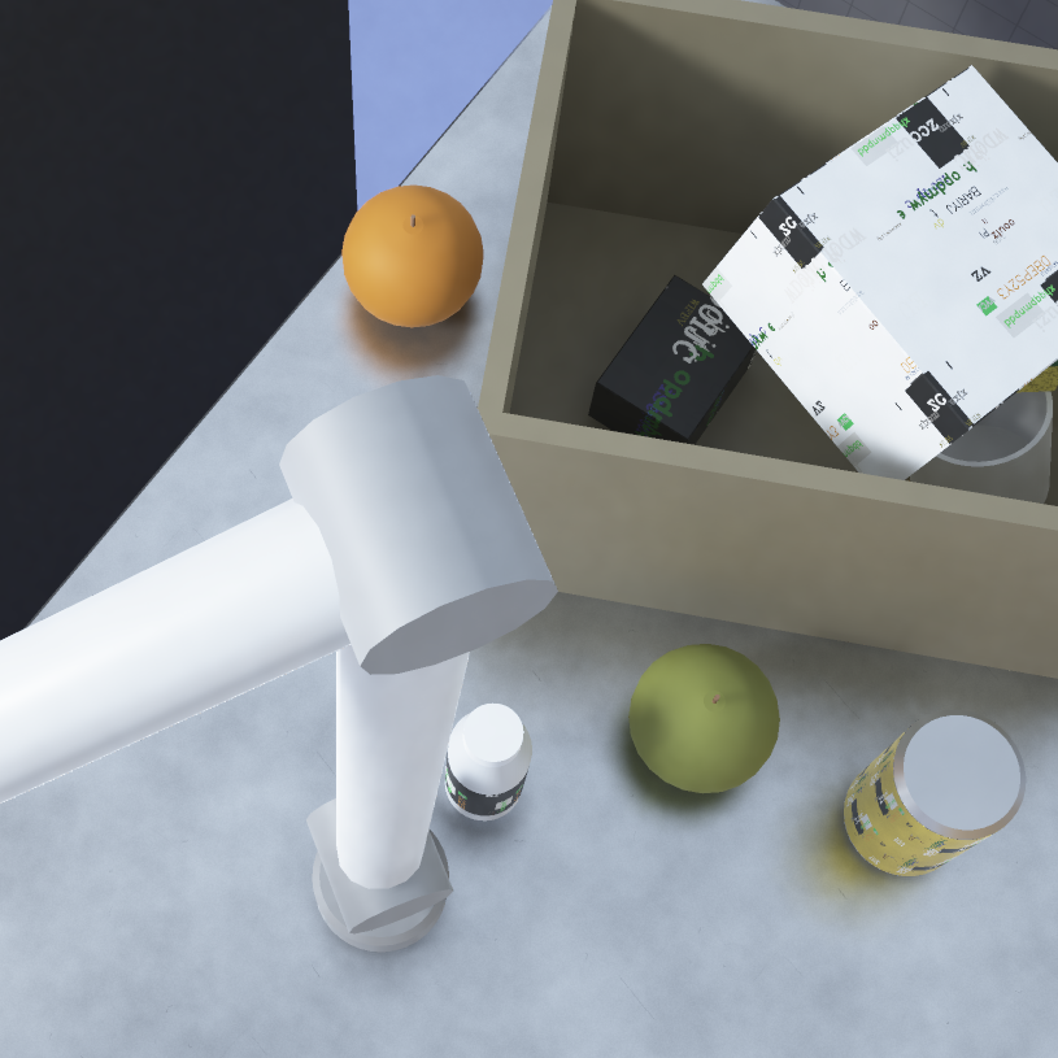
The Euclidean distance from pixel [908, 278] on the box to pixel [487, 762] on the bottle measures 31.1cm.
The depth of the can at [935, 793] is 95cm.
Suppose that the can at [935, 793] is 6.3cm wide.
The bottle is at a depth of 96.4cm.
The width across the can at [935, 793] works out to 6.3cm.
